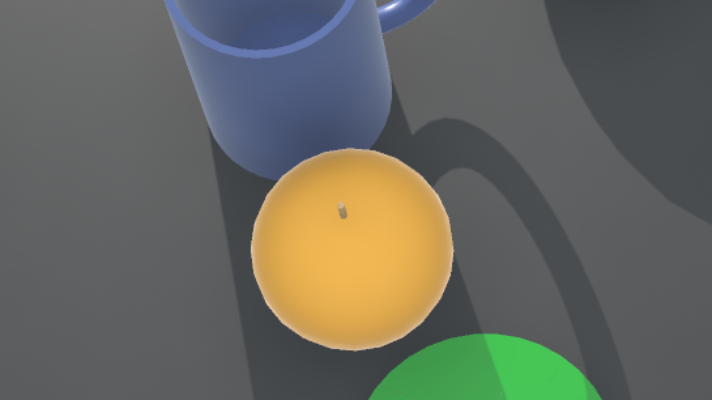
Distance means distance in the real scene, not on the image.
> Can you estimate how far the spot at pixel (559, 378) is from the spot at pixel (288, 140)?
13.1 cm
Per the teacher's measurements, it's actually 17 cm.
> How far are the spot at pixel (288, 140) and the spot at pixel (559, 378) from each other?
17 cm
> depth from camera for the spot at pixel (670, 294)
133.3 cm
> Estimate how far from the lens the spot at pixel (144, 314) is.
135.4 cm
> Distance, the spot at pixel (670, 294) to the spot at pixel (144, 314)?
25.3 cm
